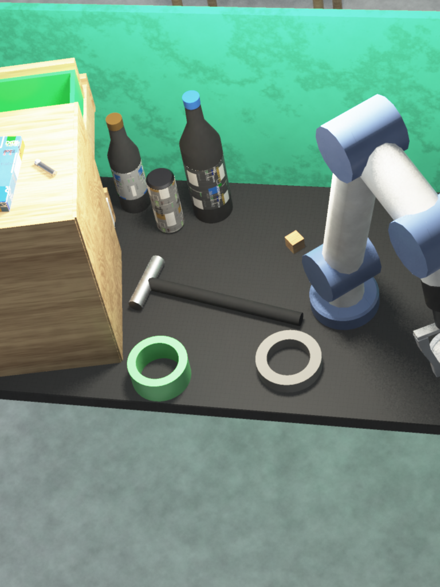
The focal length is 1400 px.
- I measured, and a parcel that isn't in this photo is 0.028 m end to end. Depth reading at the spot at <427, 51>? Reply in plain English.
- The distance between the lens and the spot at <427, 51> is 2.65 m.
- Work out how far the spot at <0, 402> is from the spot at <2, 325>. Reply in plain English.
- From the spot at <0, 402> to the spot at <2, 325> it is 1.16 m.
